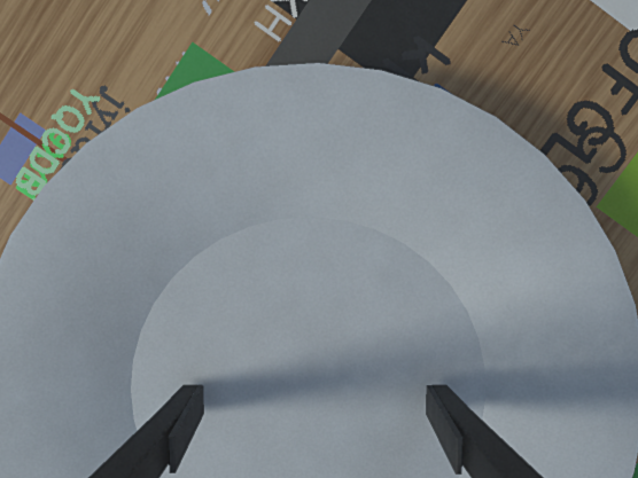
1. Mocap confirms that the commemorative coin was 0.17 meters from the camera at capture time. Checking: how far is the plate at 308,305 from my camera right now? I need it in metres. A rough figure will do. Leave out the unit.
0.15
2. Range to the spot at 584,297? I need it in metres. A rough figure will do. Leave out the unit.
0.14
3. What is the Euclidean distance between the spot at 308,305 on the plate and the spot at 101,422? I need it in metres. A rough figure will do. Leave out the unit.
0.07
